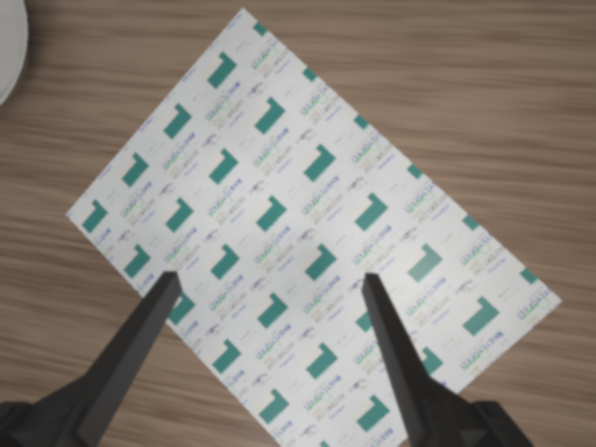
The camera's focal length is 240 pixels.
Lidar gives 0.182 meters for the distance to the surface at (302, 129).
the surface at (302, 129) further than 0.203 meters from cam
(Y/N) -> N
